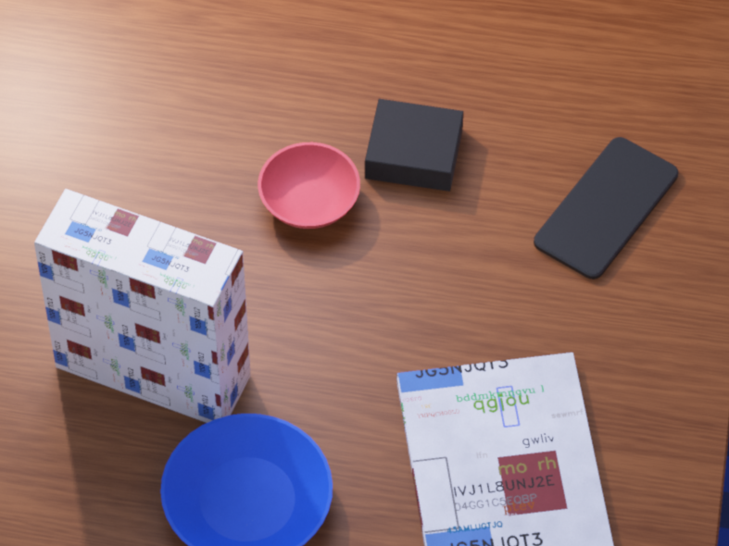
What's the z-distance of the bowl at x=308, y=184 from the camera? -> ~8.5 feet
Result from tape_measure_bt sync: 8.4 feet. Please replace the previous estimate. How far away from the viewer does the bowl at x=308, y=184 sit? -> 8.4 feet
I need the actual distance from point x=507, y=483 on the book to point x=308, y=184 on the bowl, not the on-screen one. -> ~1.2 feet
